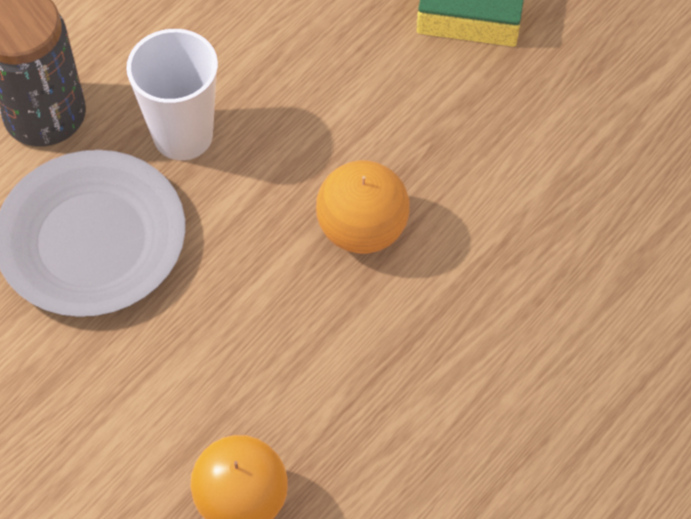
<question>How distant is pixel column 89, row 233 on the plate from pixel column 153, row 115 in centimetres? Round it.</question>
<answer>12</answer>
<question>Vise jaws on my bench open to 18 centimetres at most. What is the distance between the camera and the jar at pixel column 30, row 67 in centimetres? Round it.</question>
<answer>120</answer>
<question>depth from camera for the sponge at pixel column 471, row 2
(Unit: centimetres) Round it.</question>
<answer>133</answer>
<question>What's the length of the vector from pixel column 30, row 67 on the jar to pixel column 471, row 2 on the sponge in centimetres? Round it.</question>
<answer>40</answer>
